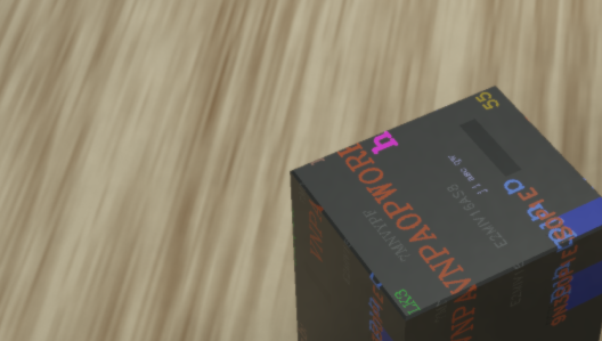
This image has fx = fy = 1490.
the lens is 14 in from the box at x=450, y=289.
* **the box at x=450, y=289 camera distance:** 14 in
